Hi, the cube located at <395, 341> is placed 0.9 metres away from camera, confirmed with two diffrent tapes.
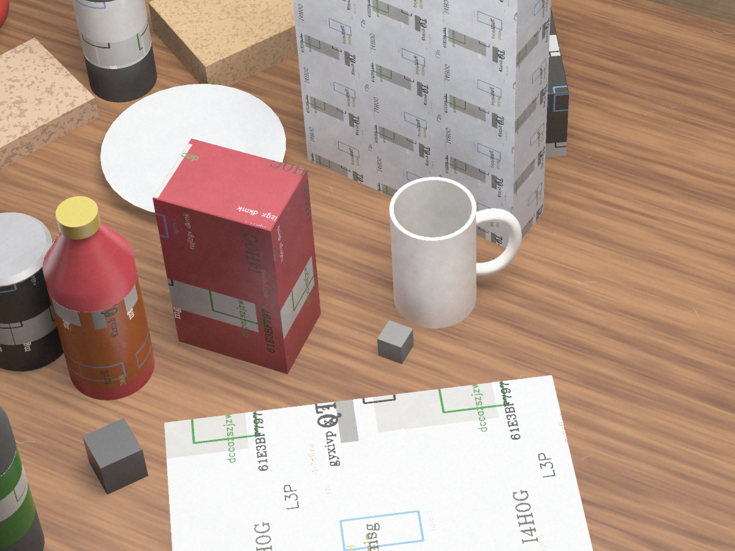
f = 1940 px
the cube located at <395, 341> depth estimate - 0.9 metres
